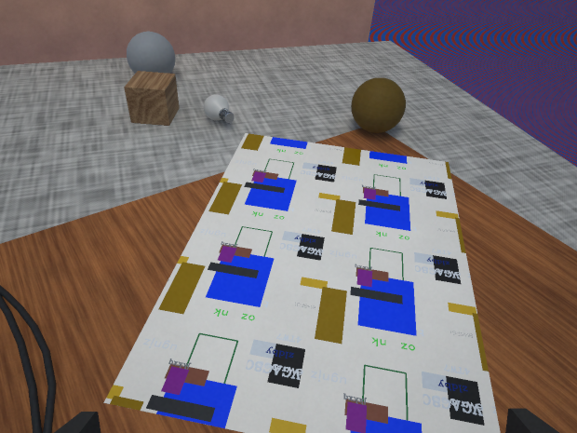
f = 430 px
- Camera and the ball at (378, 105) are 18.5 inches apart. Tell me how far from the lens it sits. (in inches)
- 18.5 inches
